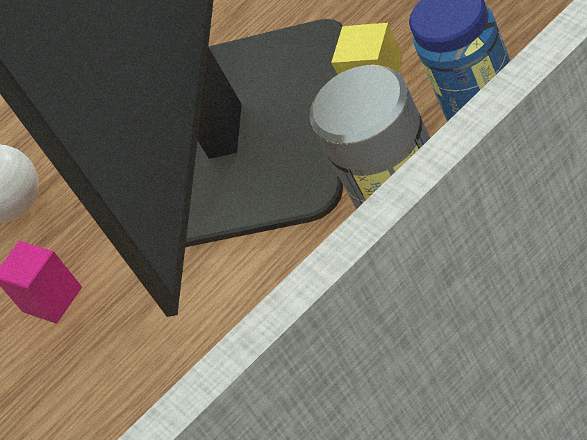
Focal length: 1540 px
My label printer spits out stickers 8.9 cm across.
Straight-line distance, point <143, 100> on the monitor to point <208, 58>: 18.1 cm.
